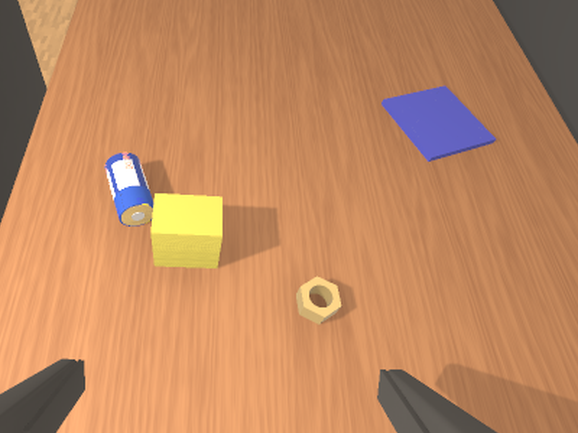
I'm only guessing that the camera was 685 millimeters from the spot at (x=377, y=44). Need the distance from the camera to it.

616 millimeters.

